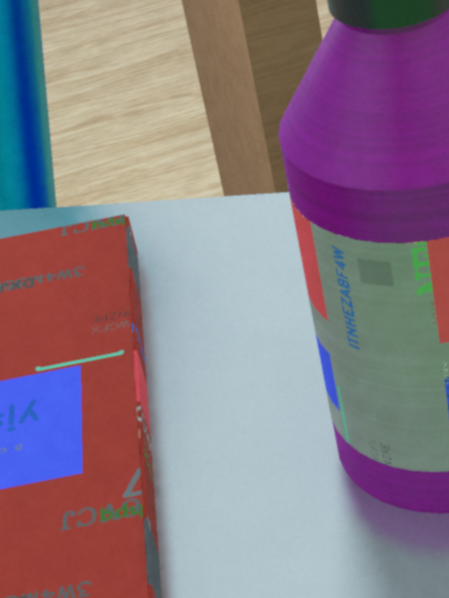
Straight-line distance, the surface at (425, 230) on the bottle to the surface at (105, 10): 2816 mm.
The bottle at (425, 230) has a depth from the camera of 356 mm.
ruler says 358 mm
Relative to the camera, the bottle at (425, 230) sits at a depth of 358 mm.
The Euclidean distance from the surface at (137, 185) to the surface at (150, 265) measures 2071 mm.
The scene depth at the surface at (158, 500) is 436 mm.
